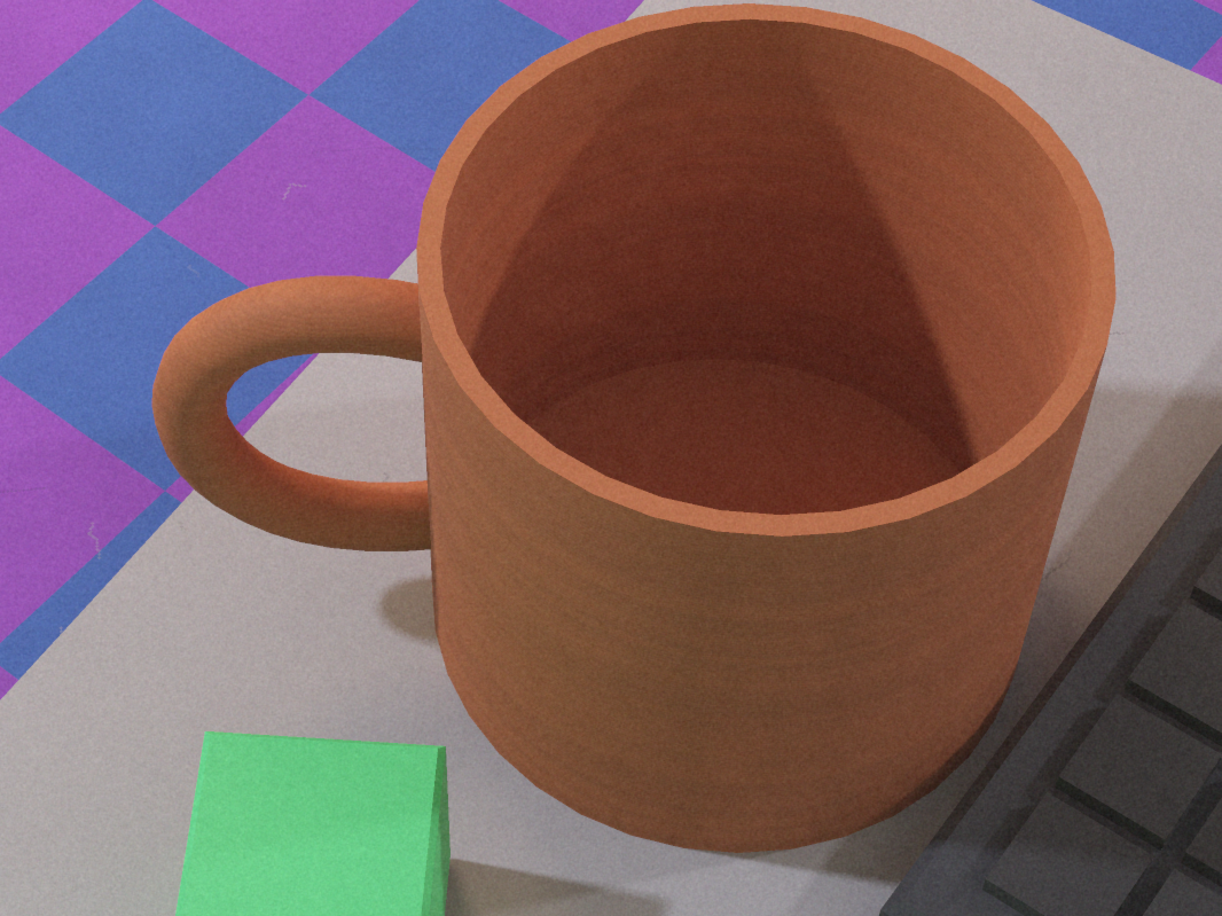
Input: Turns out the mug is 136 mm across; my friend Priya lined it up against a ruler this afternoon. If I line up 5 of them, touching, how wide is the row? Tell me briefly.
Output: Going by the figure you gave, it's 680 mm.
